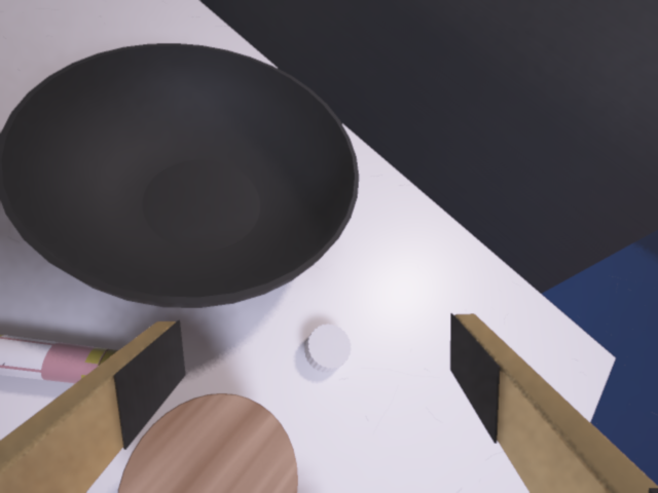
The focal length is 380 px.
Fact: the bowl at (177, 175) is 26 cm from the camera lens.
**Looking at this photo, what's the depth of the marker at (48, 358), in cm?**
17.5 cm.

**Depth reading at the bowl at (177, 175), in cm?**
26 cm.

